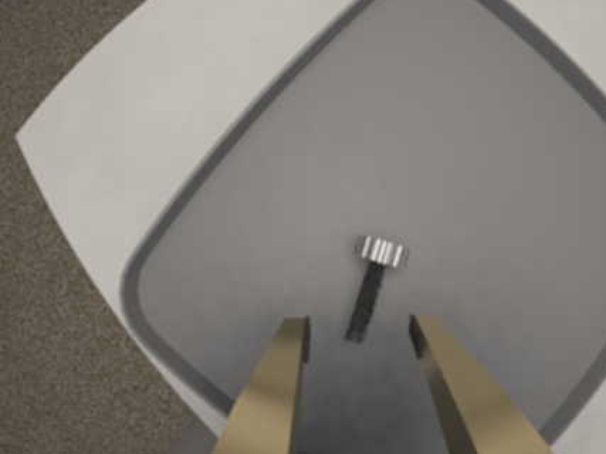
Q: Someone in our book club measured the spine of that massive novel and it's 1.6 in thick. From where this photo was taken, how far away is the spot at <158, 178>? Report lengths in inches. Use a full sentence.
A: The distance between the lens and the spot at <158, 178> is 7.5 in.
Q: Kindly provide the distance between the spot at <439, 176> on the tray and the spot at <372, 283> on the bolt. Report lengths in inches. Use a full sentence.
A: The direct distance between the spot at <439, 176> on the tray and the spot at <372, 283> on the bolt works out to 2.5 in.
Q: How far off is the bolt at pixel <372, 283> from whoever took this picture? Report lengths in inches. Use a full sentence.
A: The distance between the lens and the bolt at pixel <372, 283> is 6.4 in.
